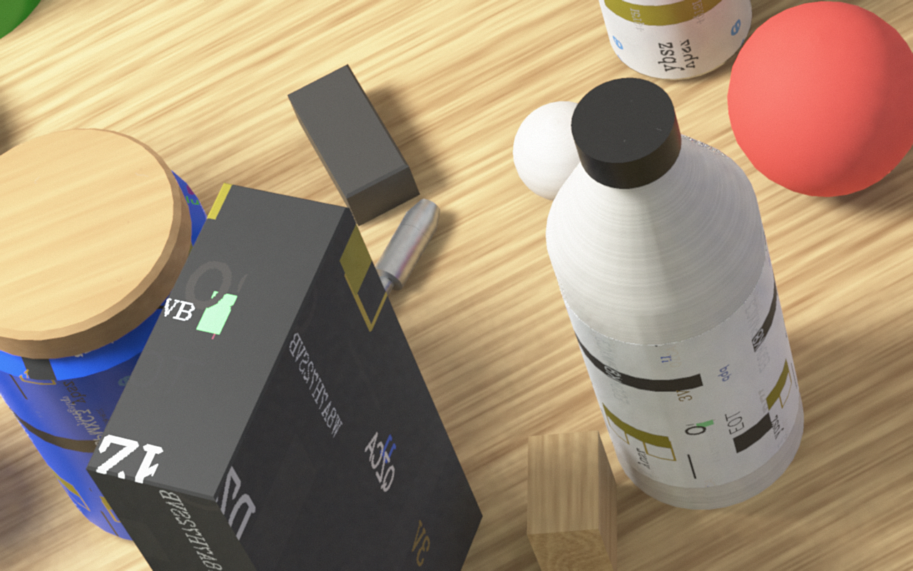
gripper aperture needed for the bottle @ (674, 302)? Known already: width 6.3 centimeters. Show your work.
Actual size ≈ 6.3 cm (as stated)
There's nothing to calculate: the width is 6.3 cm.
